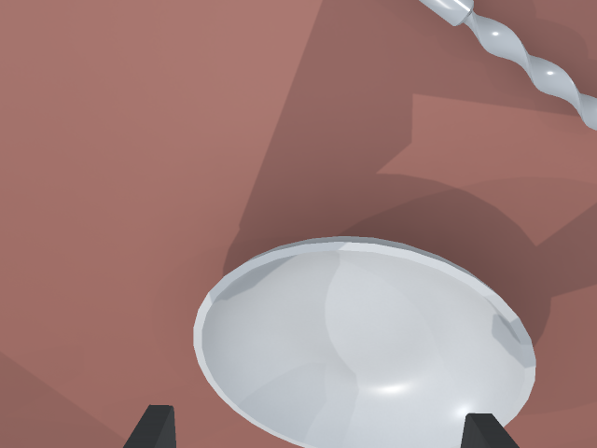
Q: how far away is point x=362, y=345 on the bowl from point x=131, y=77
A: The straight-line distance between point x=362, y=345 on the bowl and point x=131, y=77 is 4.9 inches.
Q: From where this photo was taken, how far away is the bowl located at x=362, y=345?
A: The bowl located at x=362, y=345 sits 7.7 inches from the camera.
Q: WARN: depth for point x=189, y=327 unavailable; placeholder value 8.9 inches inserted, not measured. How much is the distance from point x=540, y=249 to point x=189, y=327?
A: Taking depth into account, point x=540, y=249 and point x=189, y=327 are 5.4 inches apart.
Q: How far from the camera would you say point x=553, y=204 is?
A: In camera coordinates, point x=553, y=204 has a depth of 5.9 inches.
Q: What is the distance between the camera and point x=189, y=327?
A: Relative to the camera, point x=189, y=327 sits at a depth of 8.3 inches.
